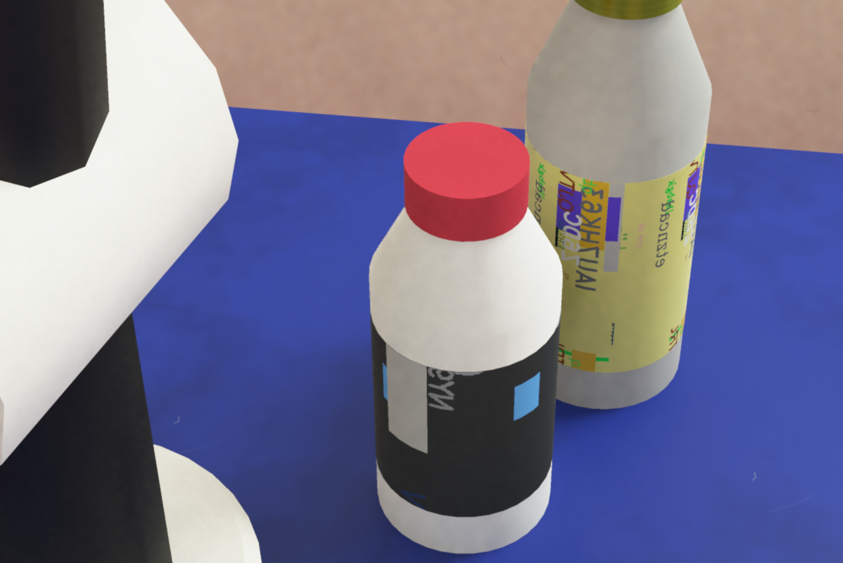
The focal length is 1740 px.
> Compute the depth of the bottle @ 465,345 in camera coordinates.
It's 42 centimetres away.
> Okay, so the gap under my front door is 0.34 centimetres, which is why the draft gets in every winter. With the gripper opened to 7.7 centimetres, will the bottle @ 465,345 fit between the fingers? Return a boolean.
true
